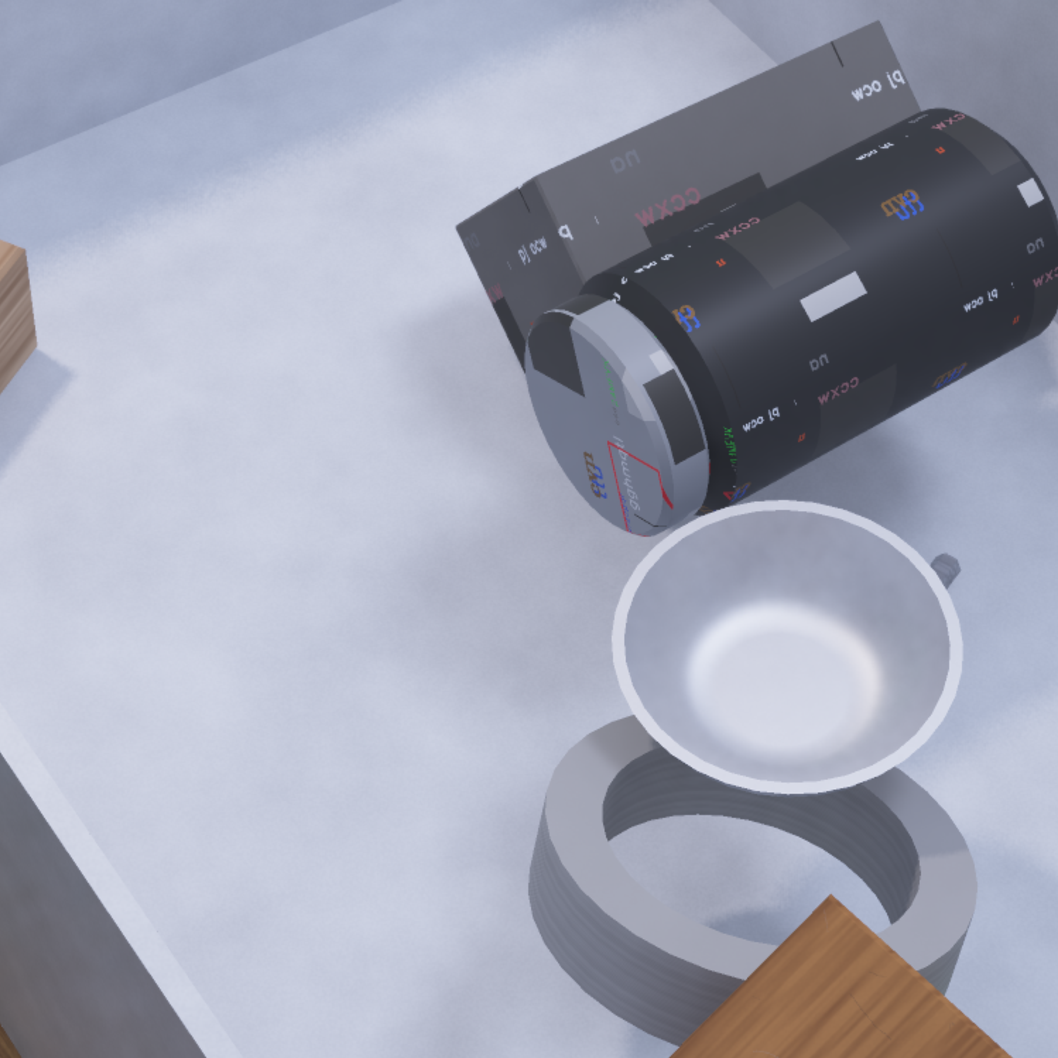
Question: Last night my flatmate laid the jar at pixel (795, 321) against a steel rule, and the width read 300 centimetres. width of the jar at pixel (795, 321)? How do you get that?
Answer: 300 centimetres can't be right, so I'll go by the picture.
Depth ~ 66.6 cm
Opposite edges: (739, 203), (857, 435)
Size in pixels = sqrt((857 - 739)**2 + (435 - 203)**2) = 260 px
Focal length ~ 2530 px
Real size = depth * size in pixels / focal length = 66.6 * 260 / 2530 = 6.8 cm
